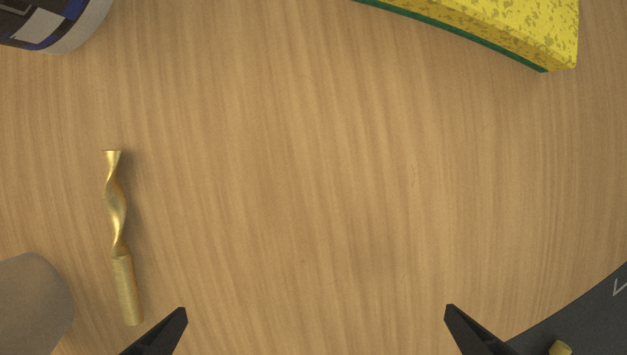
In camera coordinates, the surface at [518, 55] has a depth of 110mm.
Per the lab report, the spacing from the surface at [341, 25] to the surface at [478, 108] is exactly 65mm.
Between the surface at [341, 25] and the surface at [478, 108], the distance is 65mm.
